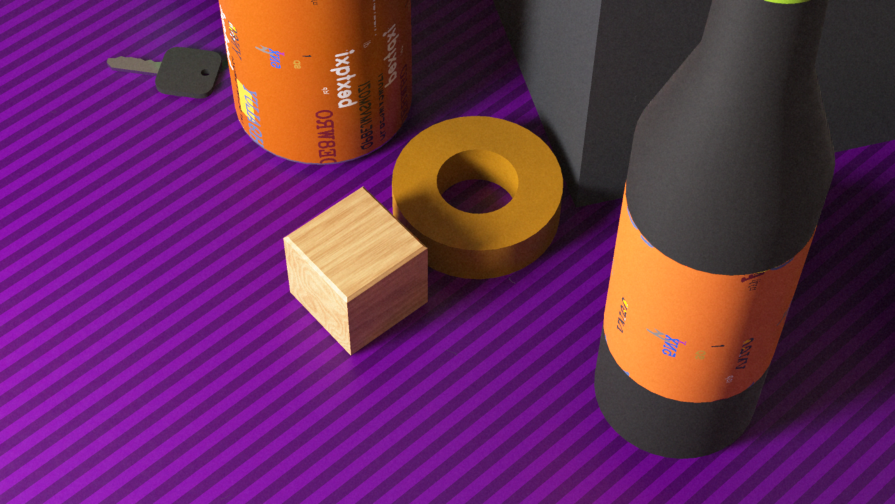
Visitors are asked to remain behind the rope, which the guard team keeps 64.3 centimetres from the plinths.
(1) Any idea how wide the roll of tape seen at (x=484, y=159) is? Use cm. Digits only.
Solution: 6.5
